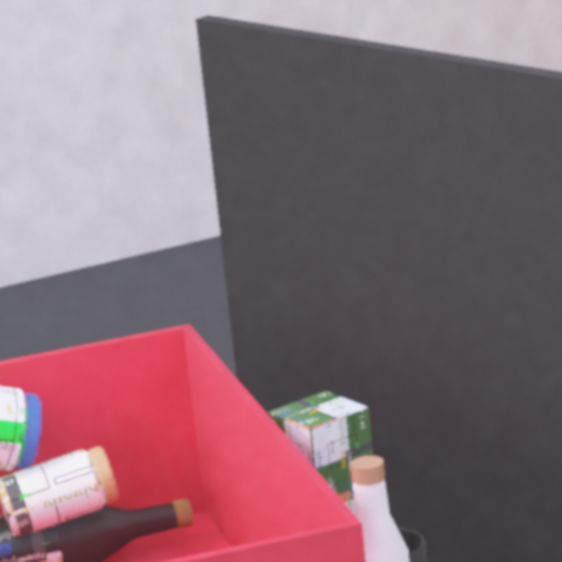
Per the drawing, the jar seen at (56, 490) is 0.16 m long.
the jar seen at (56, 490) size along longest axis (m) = 0.16
